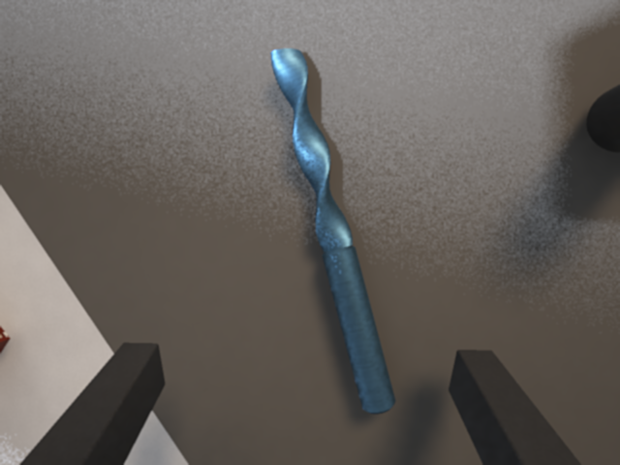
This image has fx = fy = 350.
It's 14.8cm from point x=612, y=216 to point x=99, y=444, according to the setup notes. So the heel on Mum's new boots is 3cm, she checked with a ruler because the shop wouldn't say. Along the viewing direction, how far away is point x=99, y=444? 7.3cm.
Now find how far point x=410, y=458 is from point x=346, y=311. 6.3cm.
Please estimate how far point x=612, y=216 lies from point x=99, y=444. 14.8cm.
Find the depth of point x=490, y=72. 11cm.
